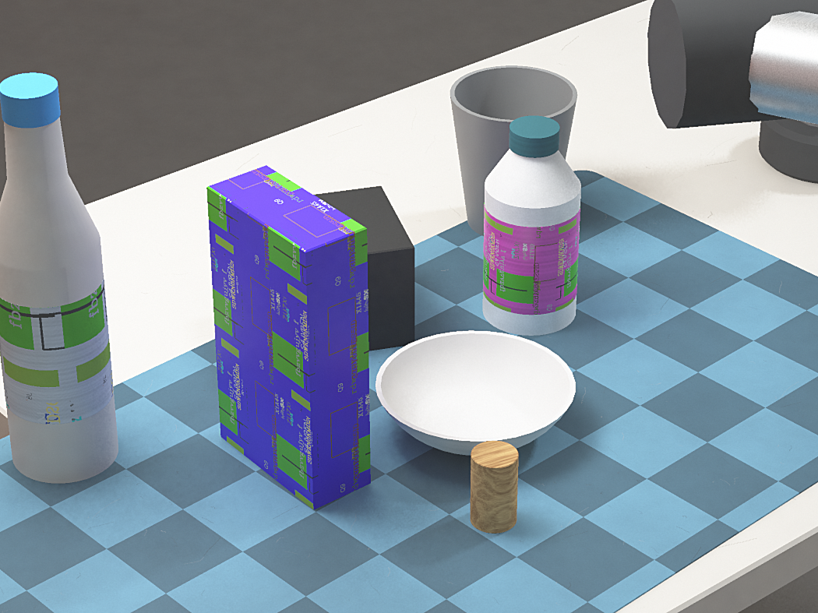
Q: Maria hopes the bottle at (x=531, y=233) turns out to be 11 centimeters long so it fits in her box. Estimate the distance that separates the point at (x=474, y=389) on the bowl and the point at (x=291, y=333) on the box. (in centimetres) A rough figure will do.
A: 18 centimeters.
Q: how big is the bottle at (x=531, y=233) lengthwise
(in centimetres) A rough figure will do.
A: 14 centimeters.
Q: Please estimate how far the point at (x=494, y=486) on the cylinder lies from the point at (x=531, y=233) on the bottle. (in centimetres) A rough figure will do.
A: 21 centimeters.
